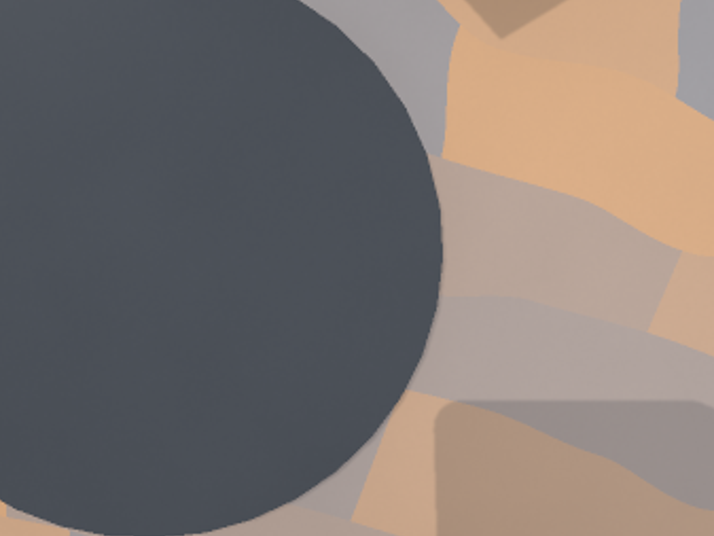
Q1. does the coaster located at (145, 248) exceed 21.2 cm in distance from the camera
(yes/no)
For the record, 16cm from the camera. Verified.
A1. No.

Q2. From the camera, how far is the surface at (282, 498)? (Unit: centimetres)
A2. Approx. 17.3 cm.

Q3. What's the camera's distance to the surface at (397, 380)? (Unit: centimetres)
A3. Approx. 17.2 cm.

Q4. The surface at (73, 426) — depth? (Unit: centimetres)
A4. Approx. 16.4 cm.

